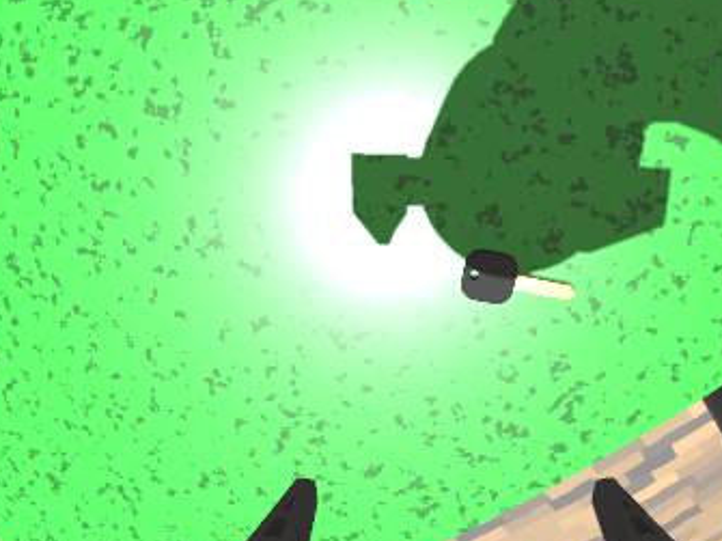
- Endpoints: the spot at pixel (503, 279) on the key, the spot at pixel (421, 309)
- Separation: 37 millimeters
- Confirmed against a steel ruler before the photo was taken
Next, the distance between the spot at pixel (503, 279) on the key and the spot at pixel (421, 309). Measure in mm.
37 millimeters
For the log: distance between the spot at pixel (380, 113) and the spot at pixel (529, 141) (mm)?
57 millimeters
